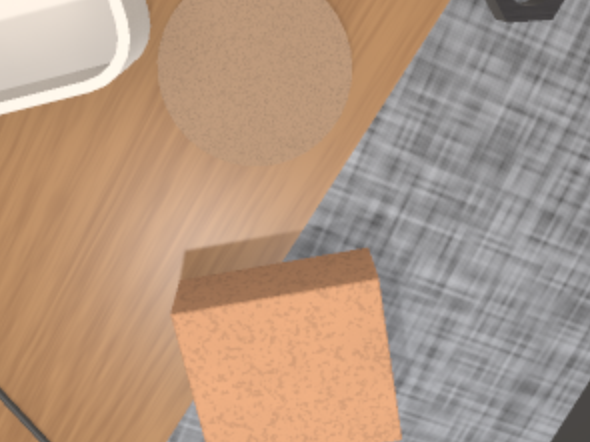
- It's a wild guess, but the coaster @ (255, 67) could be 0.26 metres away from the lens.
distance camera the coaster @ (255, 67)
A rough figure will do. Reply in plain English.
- Its depth is about 0.37 metres.
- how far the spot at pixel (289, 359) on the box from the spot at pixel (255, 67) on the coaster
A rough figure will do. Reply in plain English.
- Just about 0.16 metres.
